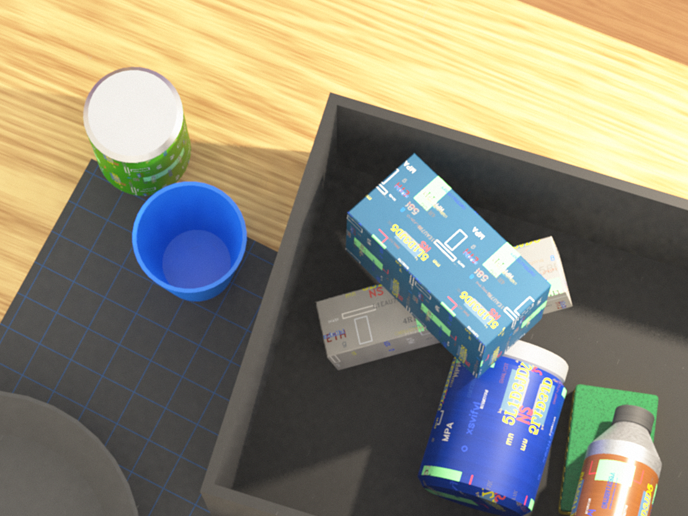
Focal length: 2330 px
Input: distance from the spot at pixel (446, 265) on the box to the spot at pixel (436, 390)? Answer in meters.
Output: 0.17 m
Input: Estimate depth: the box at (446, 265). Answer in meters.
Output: 1.65 m
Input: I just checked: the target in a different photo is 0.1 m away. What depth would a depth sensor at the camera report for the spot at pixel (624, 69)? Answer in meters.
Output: 1.85 m
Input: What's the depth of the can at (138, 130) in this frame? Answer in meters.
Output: 1.72 m
